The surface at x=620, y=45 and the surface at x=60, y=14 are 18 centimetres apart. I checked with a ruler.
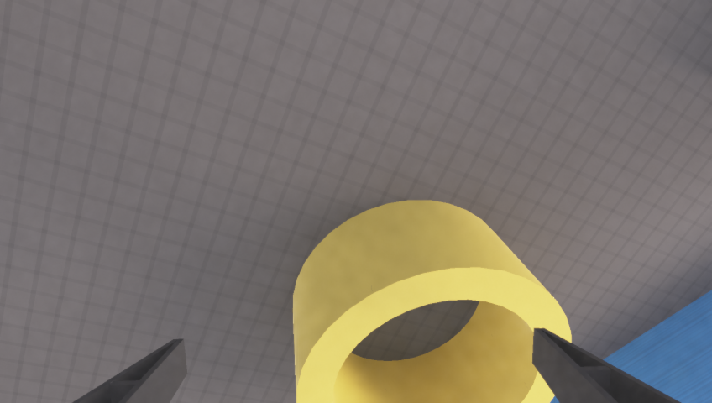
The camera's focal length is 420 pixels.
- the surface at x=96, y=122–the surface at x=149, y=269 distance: 6 centimetres
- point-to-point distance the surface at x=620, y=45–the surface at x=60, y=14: 18 centimetres
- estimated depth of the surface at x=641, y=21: 15 centimetres
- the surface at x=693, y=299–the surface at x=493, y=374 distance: 13 centimetres
